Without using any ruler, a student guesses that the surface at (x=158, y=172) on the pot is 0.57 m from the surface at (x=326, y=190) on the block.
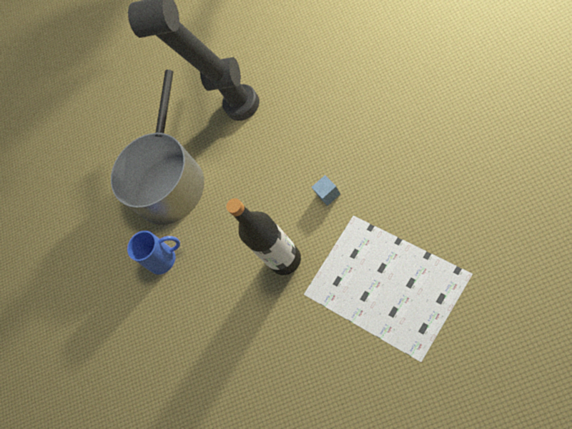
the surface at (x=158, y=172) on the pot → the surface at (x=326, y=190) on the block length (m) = 0.48
